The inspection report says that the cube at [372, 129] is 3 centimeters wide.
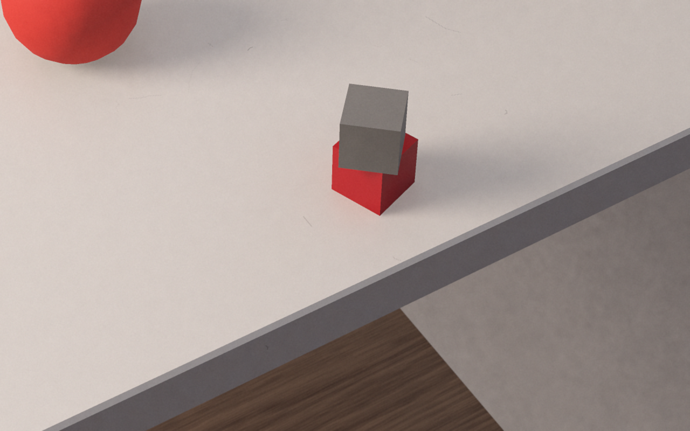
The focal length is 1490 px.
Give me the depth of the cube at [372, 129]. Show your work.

Physical size ≈ 3.0 cm (given)
Edge pixels: (339, 125), (404, 133)
Apparent size = √((404 - 339)² + (133 - 125)²) = 65 px
Depth = focal length · physical size / apparent size = 1490 · 3.0 / 65 = 68.8 cm
